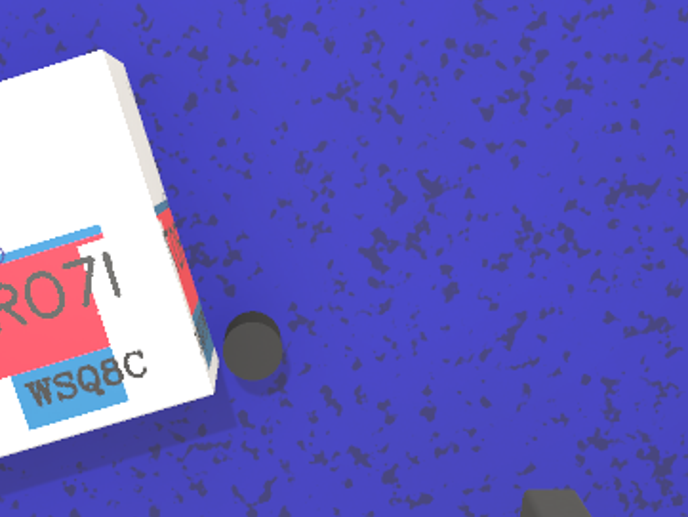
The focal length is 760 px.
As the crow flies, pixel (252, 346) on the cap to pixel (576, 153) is 0.1 metres.
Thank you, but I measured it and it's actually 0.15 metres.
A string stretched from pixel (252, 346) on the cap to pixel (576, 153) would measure 0.15 metres.
